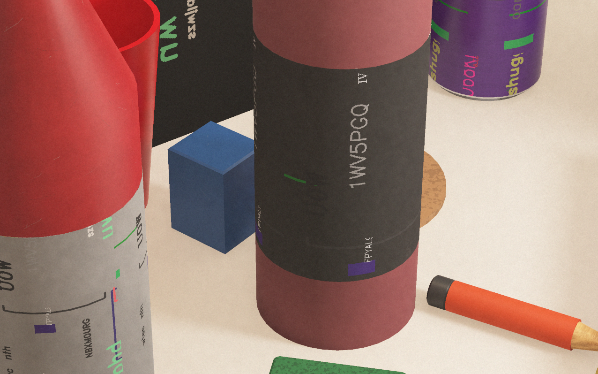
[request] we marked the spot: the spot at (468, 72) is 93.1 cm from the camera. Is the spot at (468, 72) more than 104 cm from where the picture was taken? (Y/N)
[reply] N
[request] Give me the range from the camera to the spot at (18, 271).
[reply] 59.6 cm
